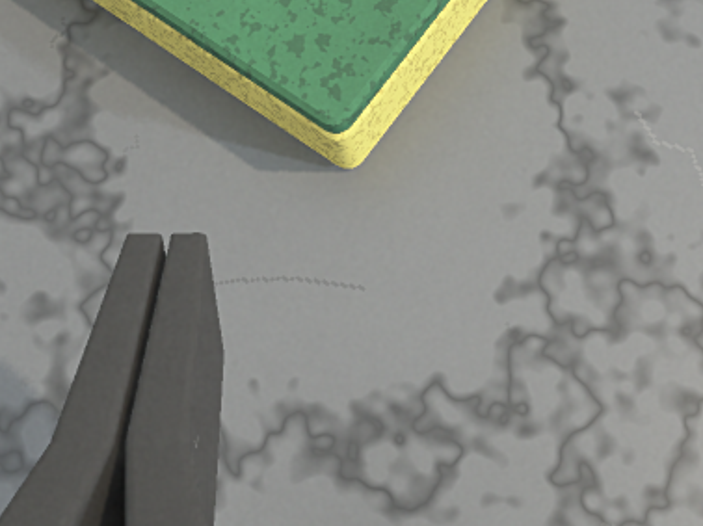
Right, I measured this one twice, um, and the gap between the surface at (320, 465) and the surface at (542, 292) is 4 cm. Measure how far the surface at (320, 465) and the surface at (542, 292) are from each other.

4 cm.

